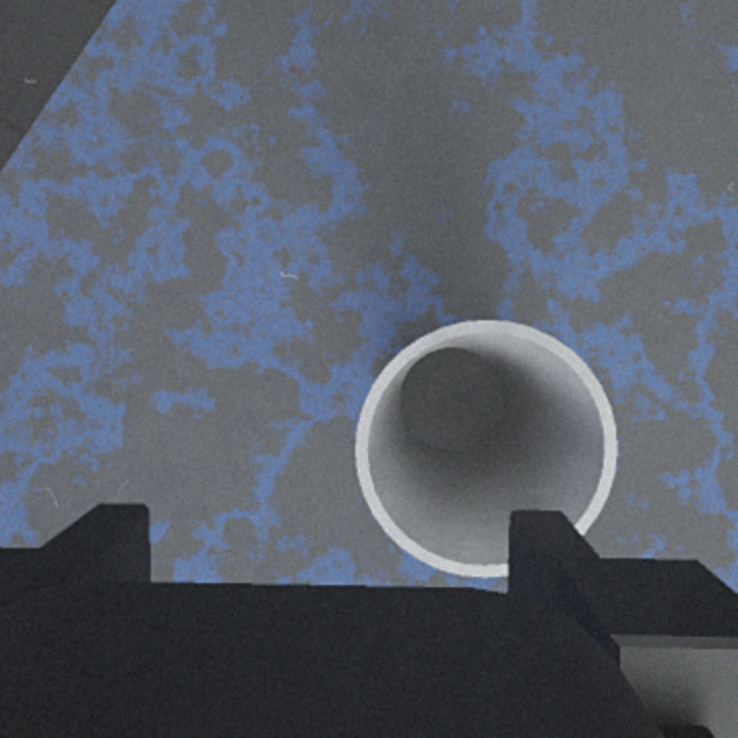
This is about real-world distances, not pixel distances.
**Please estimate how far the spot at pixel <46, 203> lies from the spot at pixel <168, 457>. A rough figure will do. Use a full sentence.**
As the crow flies, the spot at pixel <46, 203> to the spot at pixel <168, 457> is 11 centimetres.

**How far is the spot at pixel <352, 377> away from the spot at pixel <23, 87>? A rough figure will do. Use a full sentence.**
From the spot at pixel <352, 377> to the spot at pixel <23, 87> it is 17 centimetres.

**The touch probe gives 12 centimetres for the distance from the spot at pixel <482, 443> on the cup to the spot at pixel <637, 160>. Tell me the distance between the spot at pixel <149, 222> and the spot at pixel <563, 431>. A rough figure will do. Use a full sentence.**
Going straight from the spot at pixel <149, 222> to the spot at pixel <563, 431> covers 17 centimetres.

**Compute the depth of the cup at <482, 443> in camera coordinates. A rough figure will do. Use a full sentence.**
In camera coordinates, the cup at <482, 443> has a depth of 27 centimetres.

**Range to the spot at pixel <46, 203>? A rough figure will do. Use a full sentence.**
Seen from the camera, the spot at pixel <46, 203> lies at a depth of 27 centimetres.

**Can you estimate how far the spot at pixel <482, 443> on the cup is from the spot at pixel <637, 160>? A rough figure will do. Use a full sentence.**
Measured point to point, the spot at pixel <482, 443> on the cup and the spot at pixel <637, 160> are 12 centimetres apart.

